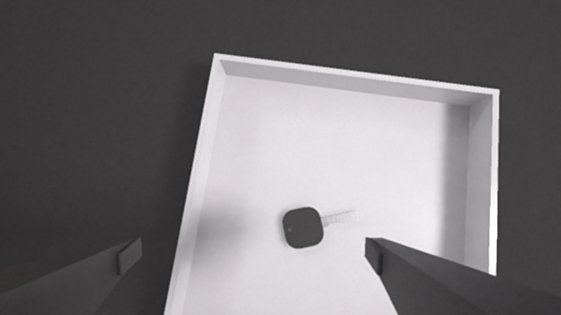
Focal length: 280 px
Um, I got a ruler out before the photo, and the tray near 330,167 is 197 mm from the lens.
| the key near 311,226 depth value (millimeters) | 187 |
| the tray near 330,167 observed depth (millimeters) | 197 |
